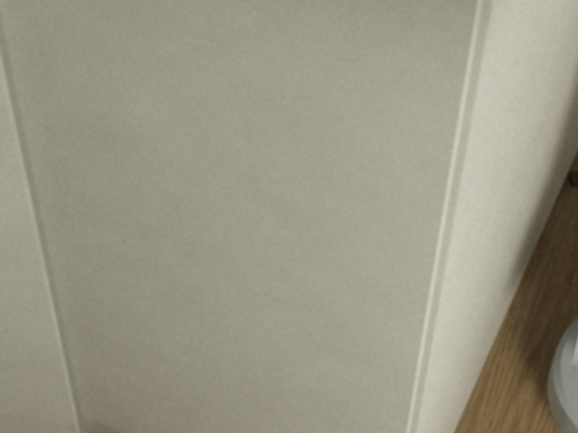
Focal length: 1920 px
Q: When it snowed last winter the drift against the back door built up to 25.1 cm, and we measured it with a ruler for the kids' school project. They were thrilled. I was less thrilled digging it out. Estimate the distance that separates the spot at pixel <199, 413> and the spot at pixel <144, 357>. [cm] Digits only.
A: 5.4
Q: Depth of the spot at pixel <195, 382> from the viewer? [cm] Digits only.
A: 101.5
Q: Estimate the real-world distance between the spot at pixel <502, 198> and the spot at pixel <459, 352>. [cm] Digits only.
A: 12.4
